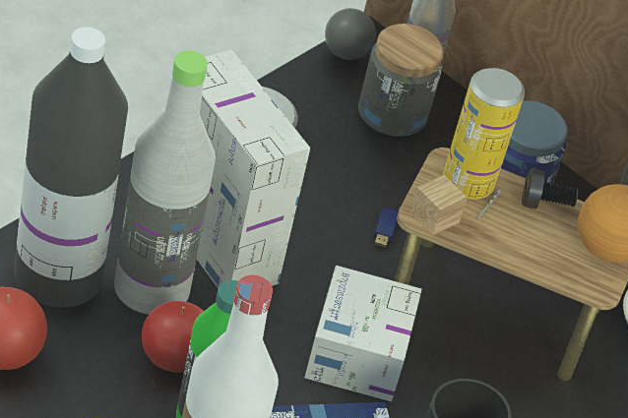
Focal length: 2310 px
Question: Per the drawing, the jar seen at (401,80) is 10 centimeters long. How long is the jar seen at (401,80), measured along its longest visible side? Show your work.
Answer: Physical span = 10.0 cm (your figure)
So the length is 10.0 cm.
